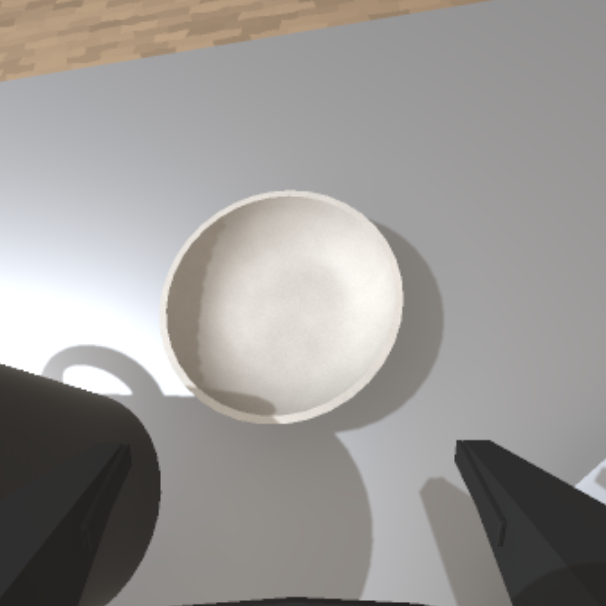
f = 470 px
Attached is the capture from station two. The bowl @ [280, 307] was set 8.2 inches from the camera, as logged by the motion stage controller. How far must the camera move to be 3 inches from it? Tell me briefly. Going by the figure you gave, it's 5.2 inches.
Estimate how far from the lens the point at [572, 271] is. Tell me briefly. 7.8 inches.
